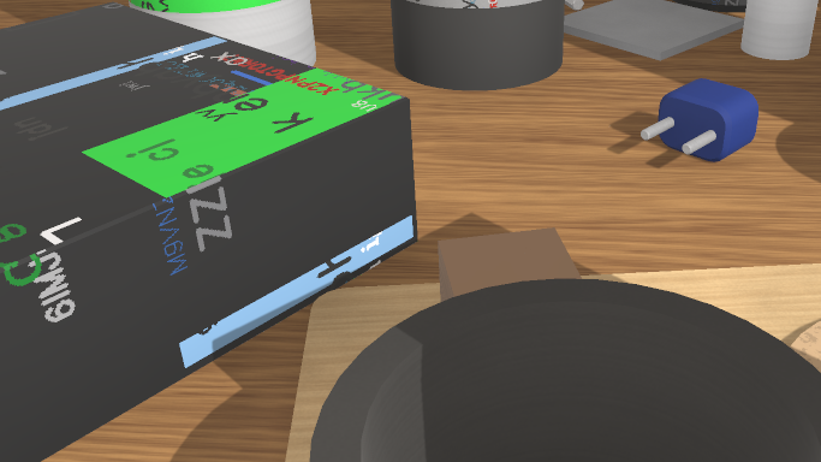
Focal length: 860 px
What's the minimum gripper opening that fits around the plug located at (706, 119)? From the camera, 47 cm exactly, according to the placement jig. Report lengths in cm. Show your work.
Distance ≈ 47.0 cm (your figure)
Edge pixels: (660, 103), (754, 134)
Apparent size = √((754 − 660)² + (134 − 103)²) = 99 px
Actual size = distance × apparent size ÷ focal length = 47.0 × 99 ÷ 860 = 5.4 cm
